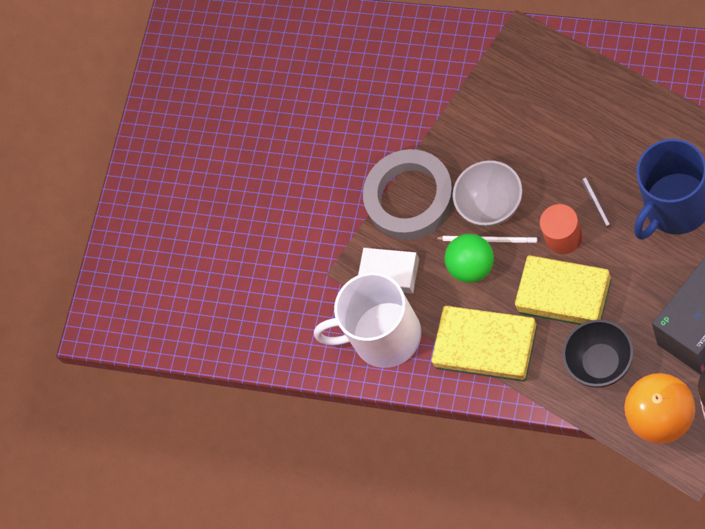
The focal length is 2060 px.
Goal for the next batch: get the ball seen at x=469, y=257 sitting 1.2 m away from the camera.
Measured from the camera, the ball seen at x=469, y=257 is 2.49 m away.
